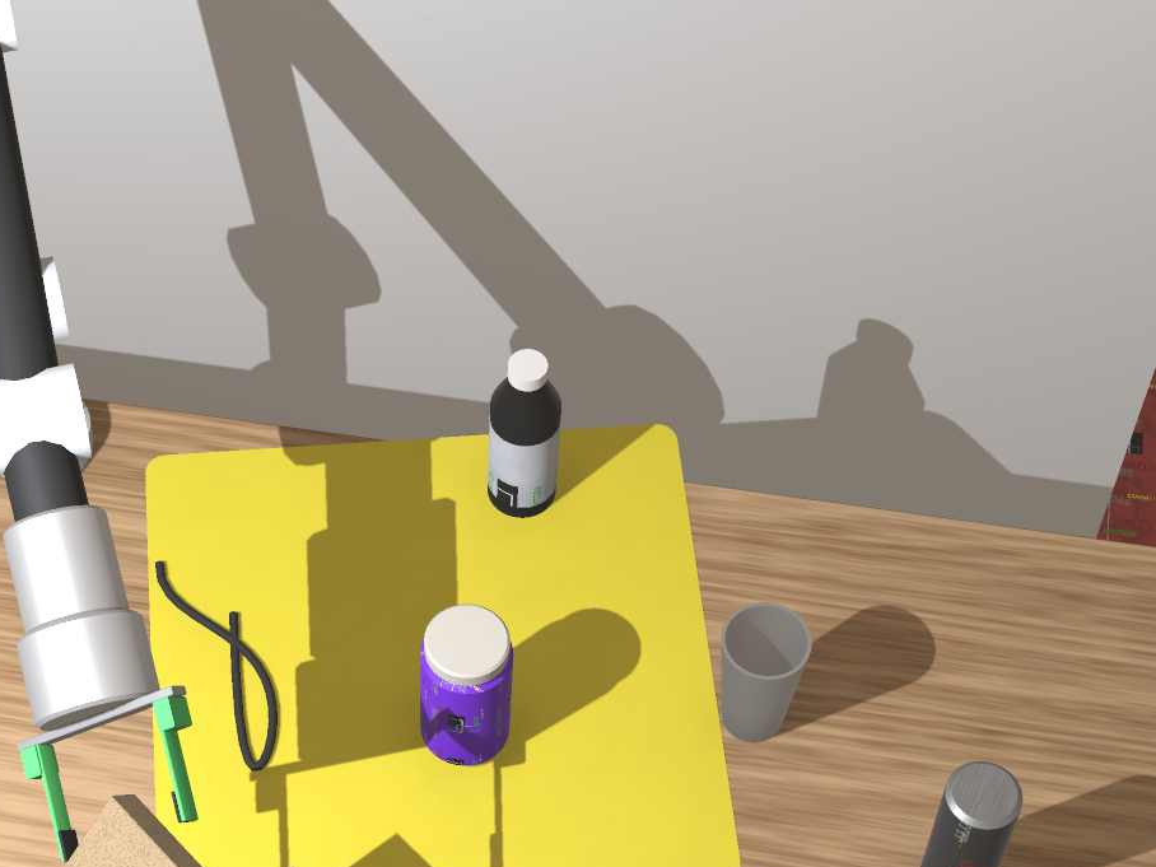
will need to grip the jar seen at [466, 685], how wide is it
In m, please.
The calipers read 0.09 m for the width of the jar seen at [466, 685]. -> 0.09 m
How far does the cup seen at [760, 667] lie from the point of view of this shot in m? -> 3.11 m
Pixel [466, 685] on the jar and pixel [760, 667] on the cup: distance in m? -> 0.34 m
